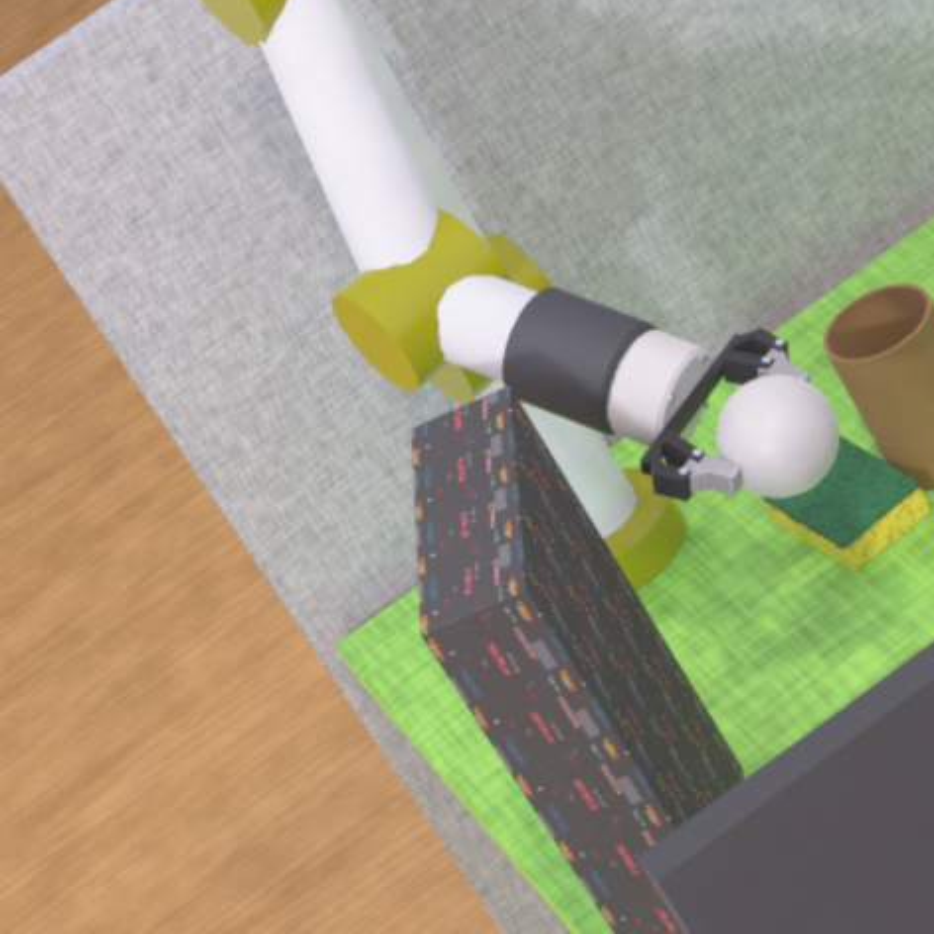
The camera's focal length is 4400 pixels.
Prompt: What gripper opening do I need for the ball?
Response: 0.06m wide.

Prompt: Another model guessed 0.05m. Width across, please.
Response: That'd be about 0.06m.

